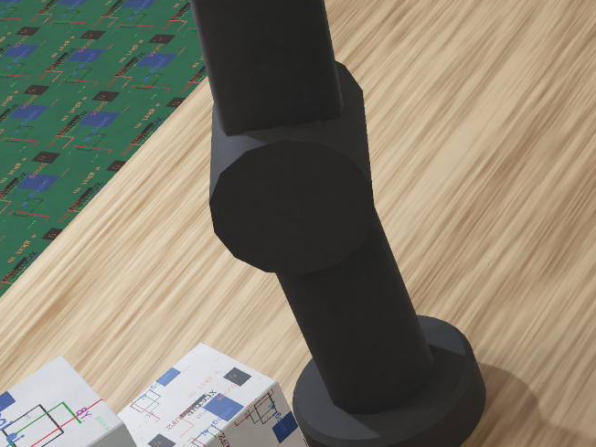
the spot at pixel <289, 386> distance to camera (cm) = 108
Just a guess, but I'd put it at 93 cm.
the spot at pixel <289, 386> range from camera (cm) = 108
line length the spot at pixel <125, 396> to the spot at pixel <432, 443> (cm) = 25
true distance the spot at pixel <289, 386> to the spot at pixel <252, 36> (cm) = 32
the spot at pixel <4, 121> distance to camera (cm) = 283
